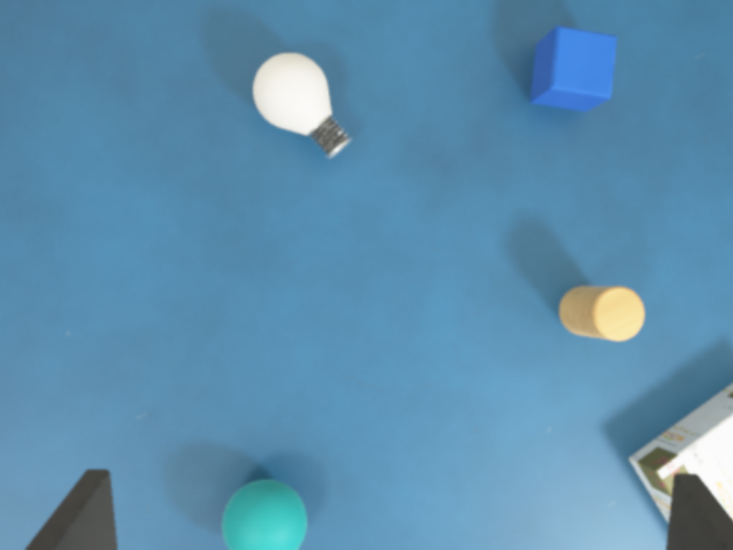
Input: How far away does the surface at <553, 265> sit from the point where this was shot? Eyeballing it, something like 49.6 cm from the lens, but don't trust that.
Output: Its depth is about 35.8 cm.
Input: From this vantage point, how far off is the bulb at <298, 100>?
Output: It's about 31.4 cm away.
